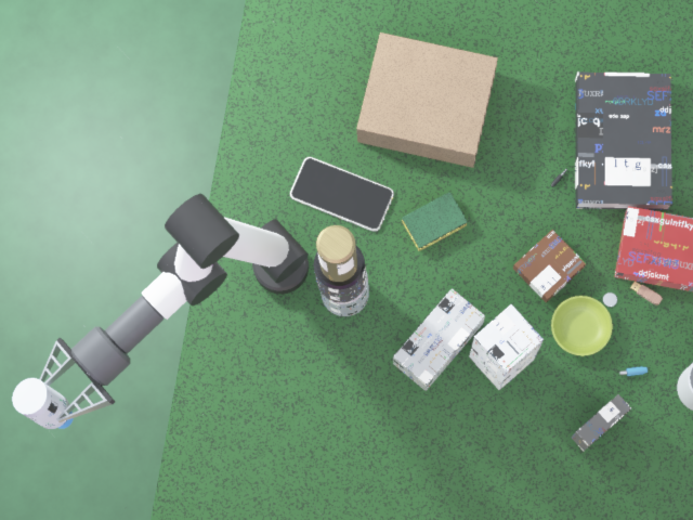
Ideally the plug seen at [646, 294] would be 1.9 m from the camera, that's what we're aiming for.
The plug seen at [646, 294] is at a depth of 2.72 m.
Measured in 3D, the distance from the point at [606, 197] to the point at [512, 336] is 0.33 m.
